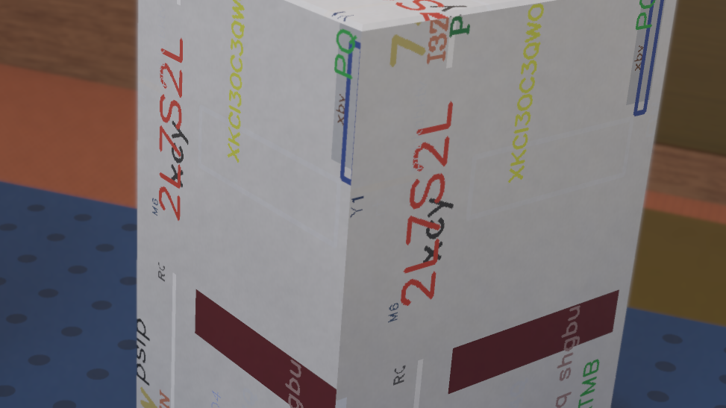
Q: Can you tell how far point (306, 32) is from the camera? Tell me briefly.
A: About 0.218 meters from the camera.
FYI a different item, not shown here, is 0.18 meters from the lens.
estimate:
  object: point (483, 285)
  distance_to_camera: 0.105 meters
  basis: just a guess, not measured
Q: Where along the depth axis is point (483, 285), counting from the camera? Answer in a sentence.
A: It's 0.247 meters away.
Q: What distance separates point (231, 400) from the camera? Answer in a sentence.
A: I'd say 0.26 meters.
